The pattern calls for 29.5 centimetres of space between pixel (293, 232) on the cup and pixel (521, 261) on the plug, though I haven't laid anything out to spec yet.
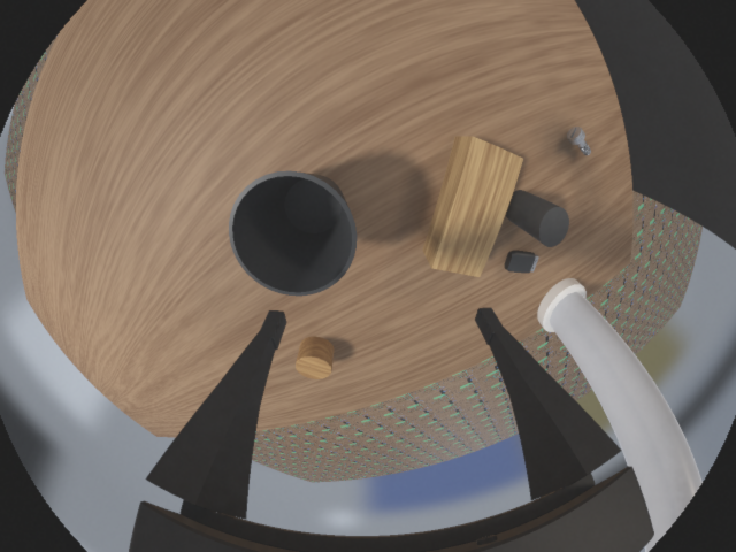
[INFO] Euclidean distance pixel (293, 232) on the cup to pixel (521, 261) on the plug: 24.9 centimetres.
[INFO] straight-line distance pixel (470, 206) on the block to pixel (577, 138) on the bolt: 16.1 centimetres.
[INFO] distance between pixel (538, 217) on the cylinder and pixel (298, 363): 30.4 centimetres.
